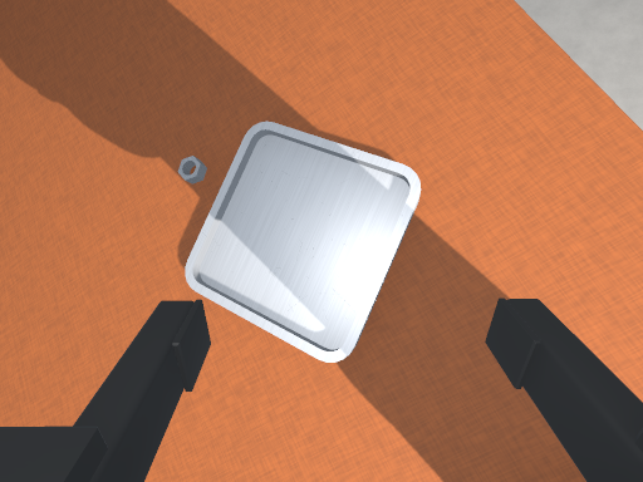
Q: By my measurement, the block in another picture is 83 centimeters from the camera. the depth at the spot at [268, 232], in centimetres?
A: Approximately 21 centimeters.
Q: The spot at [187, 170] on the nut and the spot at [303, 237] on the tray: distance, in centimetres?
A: Approximately 10 centimeters.
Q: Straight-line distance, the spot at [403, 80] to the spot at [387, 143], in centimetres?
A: Approximately 4 centimeters.
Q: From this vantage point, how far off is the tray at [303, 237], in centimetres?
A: Approximately 20 centimeters.
